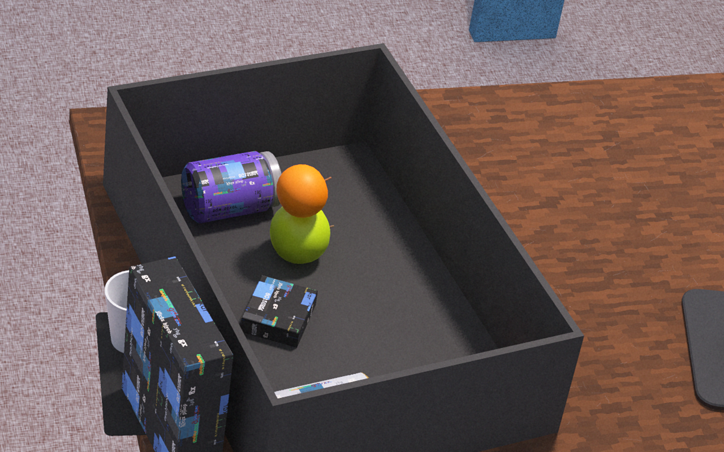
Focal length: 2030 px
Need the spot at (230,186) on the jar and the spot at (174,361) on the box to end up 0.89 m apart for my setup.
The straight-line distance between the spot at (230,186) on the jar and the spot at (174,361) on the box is 0.46 m.
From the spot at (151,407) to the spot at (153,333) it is 0.12 m.
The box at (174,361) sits 2.28 m from the camera.
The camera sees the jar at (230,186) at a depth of 2.69 m.
